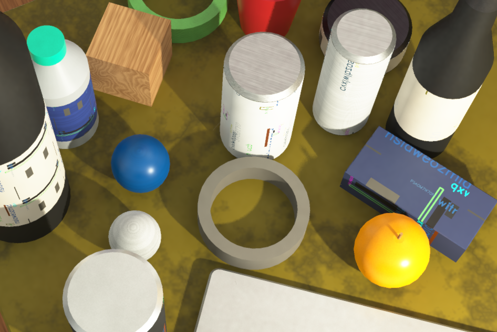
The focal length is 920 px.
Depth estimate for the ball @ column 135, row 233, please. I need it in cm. Roughly 76.3 centimetres.
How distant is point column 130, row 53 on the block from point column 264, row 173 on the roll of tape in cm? I get 16 centimetres.
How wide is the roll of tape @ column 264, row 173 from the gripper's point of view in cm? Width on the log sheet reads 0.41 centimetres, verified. Roughly 9.7 centimetres. The 0.41 centimetres figure must have the wrong number or unit.
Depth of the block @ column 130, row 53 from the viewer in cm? Its depth is about 81.4 centimetres.
